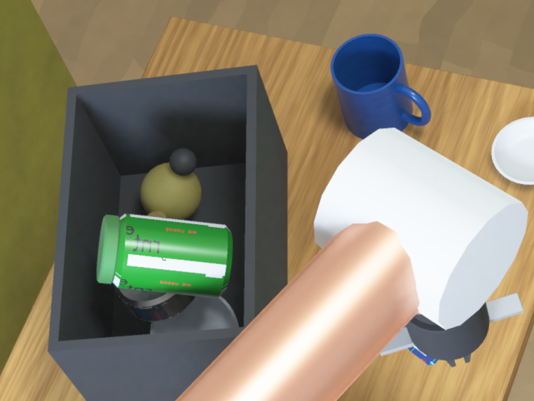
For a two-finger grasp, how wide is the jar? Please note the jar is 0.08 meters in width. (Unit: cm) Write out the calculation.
Real span = 8.0 cm (your figure)
No estimate is needed, so the answer is 8.0 cm.
